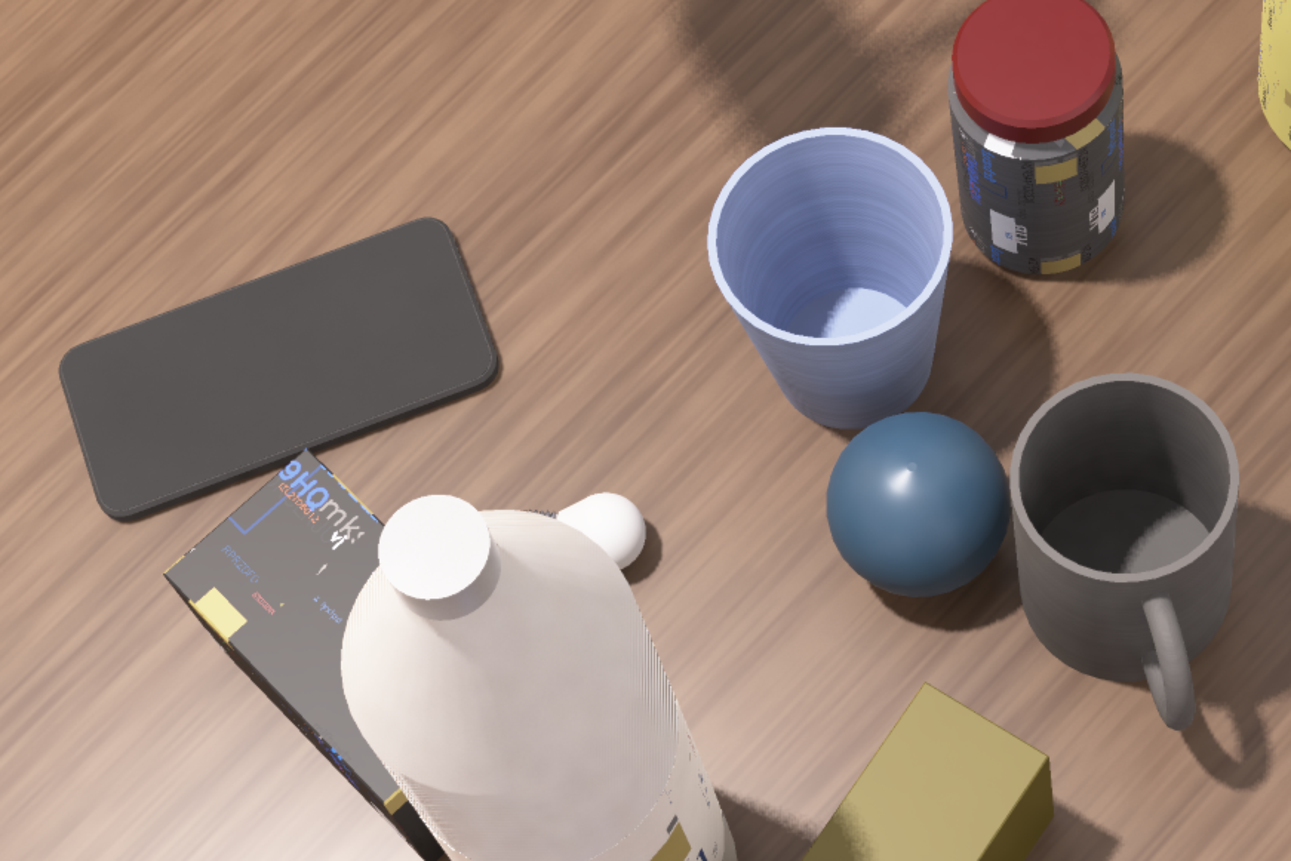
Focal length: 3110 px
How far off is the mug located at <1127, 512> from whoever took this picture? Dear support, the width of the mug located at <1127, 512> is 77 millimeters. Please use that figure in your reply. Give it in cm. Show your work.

Real span = 7.7 cm (your figure)
Edge pixels: (1016, 541), (1232, 557)
Span in the image = sqrt((1232 - 1016)^2 + (557 - 541)^2) = 217 px
Distance from the camera = focal length * real span / span in the image = 3110 * 7.7 / 217 = 110.4 cm
